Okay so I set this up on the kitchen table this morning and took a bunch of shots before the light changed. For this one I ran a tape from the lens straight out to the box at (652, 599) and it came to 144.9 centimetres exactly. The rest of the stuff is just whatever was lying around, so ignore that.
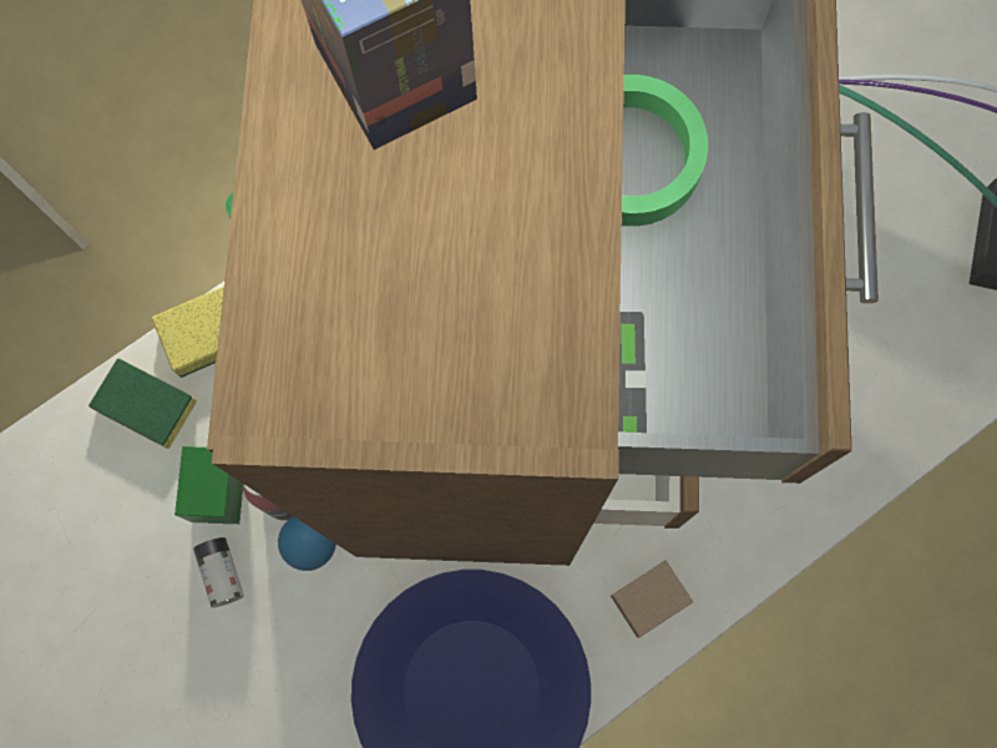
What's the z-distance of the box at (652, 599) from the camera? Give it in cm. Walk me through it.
Depth: about 144.9 cm (from the question)
There's nothing to calculate: the depth is 144.9 cm.
